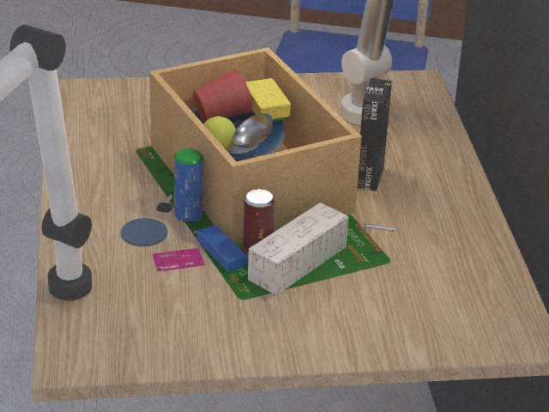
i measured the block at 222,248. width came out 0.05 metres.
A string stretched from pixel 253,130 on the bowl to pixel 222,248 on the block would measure 0.3 metres.
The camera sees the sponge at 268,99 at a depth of 2.94 metres.
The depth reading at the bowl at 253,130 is 2.87 metres.
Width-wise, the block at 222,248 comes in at 0.05 metres.
